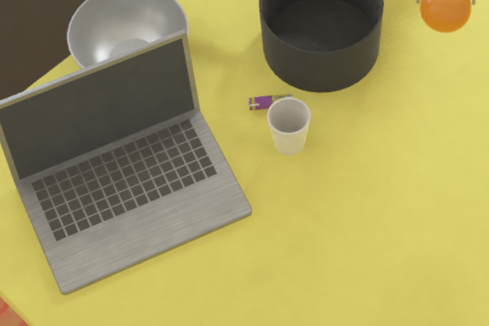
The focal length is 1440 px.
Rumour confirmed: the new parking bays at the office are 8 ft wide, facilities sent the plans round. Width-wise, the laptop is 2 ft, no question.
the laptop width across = 2 ft
